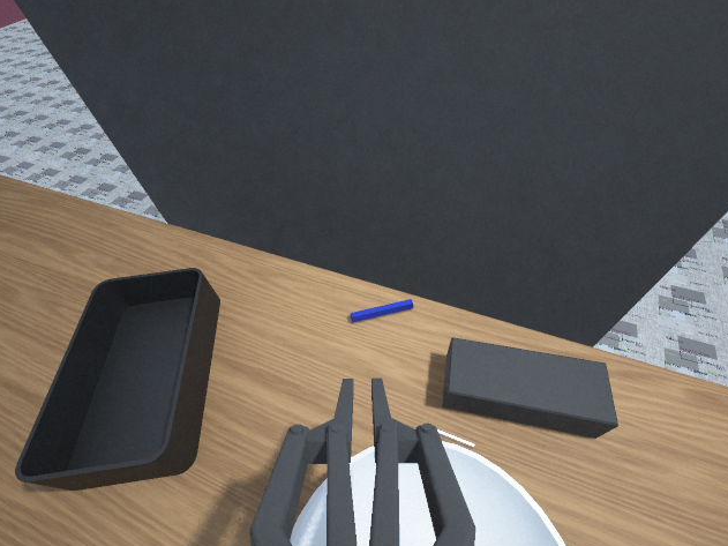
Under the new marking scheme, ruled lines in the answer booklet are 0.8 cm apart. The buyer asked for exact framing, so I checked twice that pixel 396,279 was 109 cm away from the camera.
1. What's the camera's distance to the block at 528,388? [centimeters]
28.7 cm
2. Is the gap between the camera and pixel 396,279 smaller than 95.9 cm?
no
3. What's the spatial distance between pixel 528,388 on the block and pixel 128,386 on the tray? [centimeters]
37.6 cm
